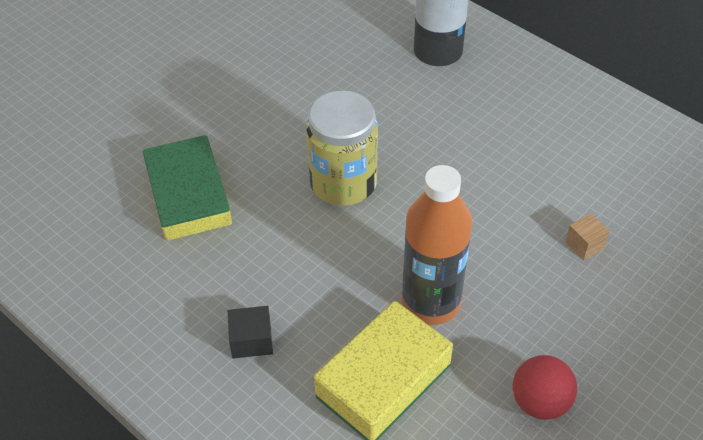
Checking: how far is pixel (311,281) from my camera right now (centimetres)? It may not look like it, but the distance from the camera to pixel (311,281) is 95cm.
95
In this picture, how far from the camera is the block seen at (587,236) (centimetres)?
94.6
